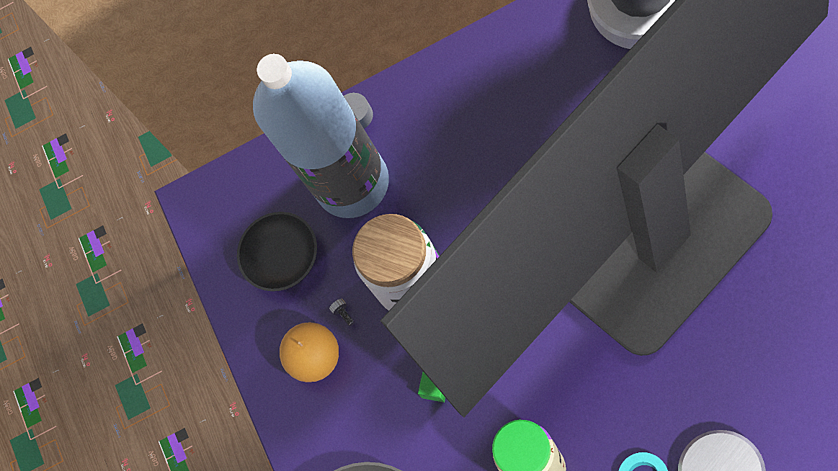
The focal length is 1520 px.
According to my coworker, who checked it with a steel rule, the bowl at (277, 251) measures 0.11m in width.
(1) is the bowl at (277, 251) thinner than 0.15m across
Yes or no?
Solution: yes
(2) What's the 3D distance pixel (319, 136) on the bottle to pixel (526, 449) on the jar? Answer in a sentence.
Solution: The Euclidean distance from pixel (319, 136) on the bottle to pixel (526, 449) on the jar measures 0.45m.
